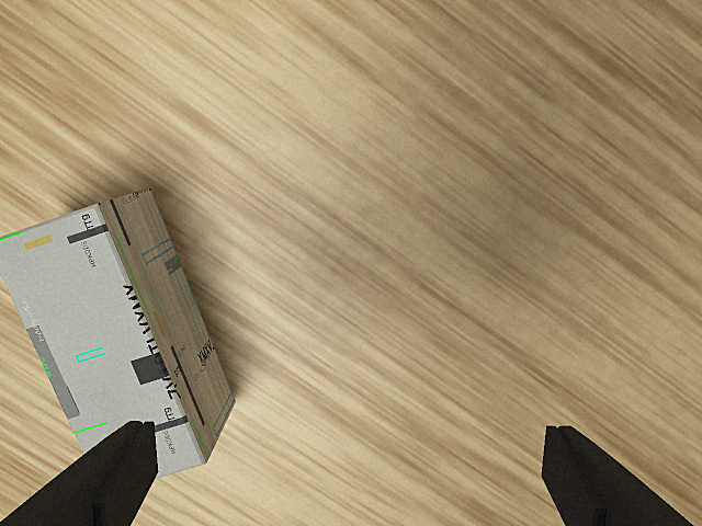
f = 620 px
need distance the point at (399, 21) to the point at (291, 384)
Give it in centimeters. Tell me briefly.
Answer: Roughly 11.9 centimeters in a straight line.
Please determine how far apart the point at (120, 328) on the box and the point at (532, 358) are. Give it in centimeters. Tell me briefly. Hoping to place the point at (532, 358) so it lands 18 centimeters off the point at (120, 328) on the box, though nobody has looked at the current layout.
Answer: Roughly 12.8 centimeters in a straight line.
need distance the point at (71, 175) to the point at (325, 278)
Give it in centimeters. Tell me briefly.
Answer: Looks like 8.6 centimeters.
